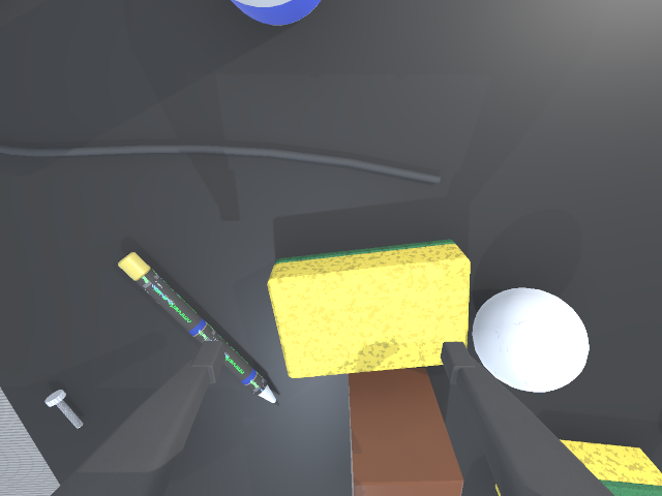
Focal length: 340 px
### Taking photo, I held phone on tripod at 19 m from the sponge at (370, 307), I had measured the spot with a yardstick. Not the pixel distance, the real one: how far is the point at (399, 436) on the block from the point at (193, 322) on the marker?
14.4 cm

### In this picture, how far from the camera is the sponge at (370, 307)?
Roughly 19.3 cm. The 19 m figure must have the wrong number or unit.

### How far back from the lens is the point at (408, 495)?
17.7 cm

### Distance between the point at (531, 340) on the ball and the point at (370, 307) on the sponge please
8.3 cm

